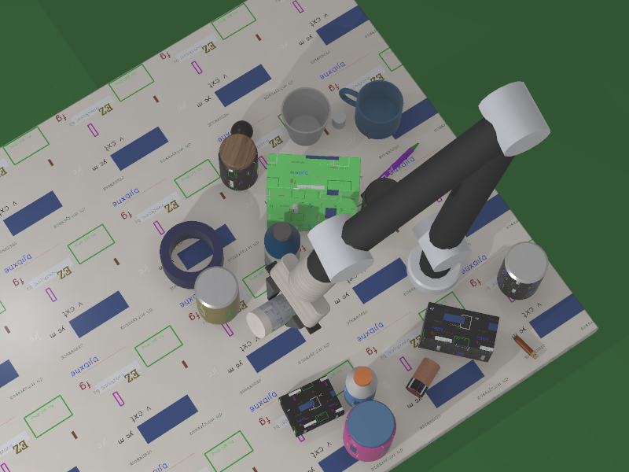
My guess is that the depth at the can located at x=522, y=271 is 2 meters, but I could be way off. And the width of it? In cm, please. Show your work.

Distance ≈ 279.7 cm
Opposite edges: (503, 261), (541, 280)
Span in the image = √((541 − 503)² + (280 − 261)²) = 42 px
Focal length ≈ 1660 px
Physical span = distance × span in the image ÷ focal length = 279.7 × 42 ÷ 1660 = 7.1 cm
